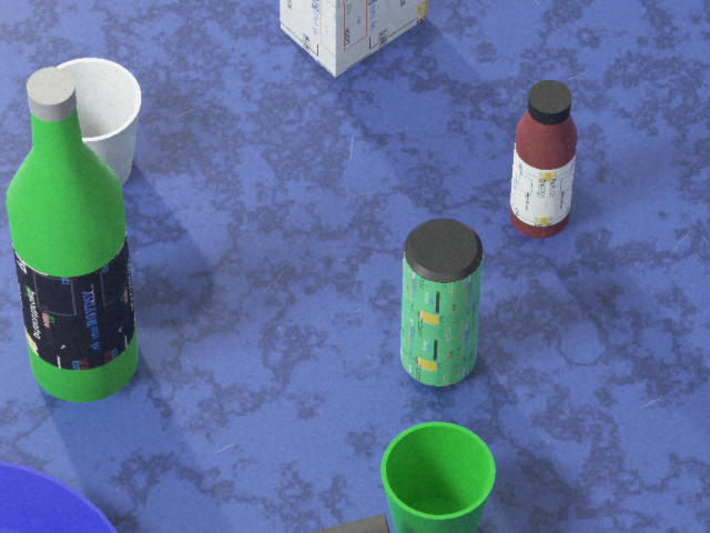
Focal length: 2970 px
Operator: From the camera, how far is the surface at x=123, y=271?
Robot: ~1.99 m
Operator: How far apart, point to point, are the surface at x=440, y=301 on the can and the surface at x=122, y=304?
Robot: ~0.22 m
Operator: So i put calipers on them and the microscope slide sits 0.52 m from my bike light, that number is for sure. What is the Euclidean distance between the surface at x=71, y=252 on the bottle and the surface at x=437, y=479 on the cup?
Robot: ~0.3 m
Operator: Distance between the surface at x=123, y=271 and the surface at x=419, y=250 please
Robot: ~0.2 m
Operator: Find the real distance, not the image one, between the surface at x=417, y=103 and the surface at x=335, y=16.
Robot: ~0.1 m
